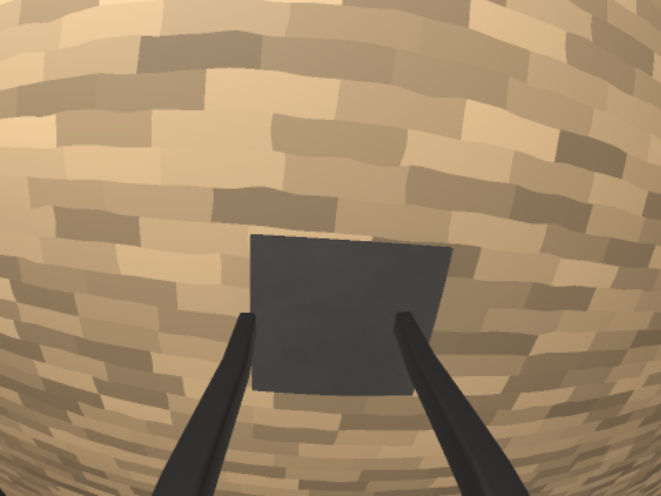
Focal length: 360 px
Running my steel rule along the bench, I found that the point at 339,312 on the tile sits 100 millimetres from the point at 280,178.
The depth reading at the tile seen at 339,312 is 248 millimetres.
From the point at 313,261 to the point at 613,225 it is 253 millimetres.
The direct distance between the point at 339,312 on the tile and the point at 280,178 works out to 100 millimetres.
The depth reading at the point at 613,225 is 239 millimetres.
